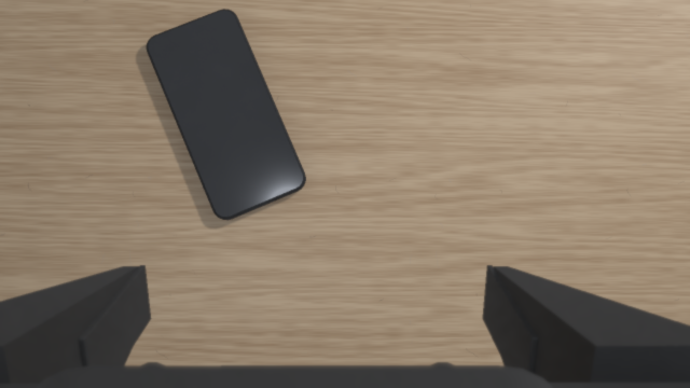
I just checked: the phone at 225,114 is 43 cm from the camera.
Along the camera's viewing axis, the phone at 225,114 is 43 cm out.
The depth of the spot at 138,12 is 44.5 cm.
